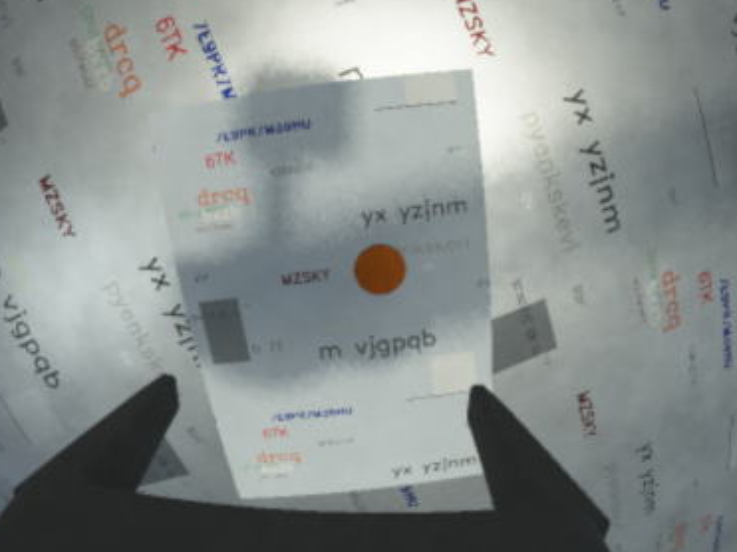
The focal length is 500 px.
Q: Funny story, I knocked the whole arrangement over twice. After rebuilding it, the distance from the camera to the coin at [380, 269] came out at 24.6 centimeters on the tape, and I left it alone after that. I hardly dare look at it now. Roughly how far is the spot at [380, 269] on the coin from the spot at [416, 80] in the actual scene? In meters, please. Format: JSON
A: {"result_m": 0.093}
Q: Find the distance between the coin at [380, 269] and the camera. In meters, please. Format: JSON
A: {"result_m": 0.246}
